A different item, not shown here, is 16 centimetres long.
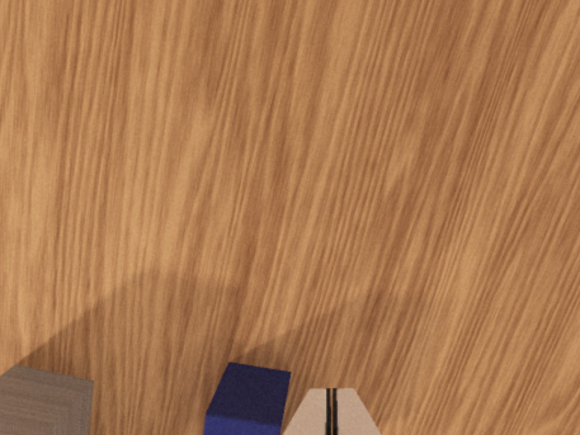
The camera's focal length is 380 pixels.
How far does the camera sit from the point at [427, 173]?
about 23.9 centimetres
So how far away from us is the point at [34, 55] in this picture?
about 25.2 centimetres
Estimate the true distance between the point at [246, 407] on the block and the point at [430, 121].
about 21.8 centimetres
